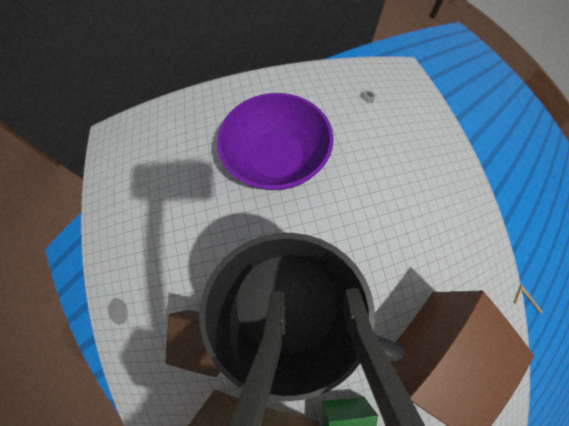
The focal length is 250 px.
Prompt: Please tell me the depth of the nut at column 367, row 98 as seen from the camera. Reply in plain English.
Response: I'd estimate 0.233 meters.

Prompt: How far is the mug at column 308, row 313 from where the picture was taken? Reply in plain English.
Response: Depth: 0.178 meters.

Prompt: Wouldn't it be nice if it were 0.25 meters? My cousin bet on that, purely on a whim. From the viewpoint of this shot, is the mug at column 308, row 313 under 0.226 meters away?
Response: yes

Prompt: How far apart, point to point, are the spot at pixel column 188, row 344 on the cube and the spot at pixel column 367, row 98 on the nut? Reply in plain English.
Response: Roughly 0.274 meters.

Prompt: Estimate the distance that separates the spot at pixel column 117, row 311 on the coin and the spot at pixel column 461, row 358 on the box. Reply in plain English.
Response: Approximately 0.27 meters.

